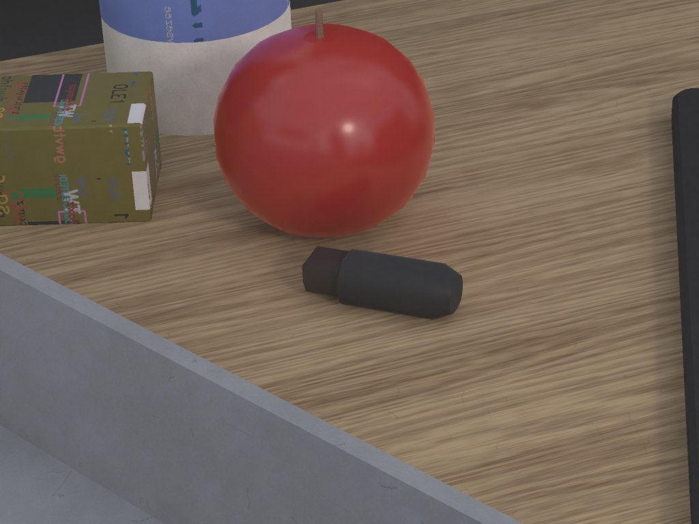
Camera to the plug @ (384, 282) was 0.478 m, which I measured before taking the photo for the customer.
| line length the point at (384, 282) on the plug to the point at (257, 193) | 0.044 m |
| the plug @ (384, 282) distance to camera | 0.478 m |
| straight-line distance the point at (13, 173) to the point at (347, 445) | 0.198 m |
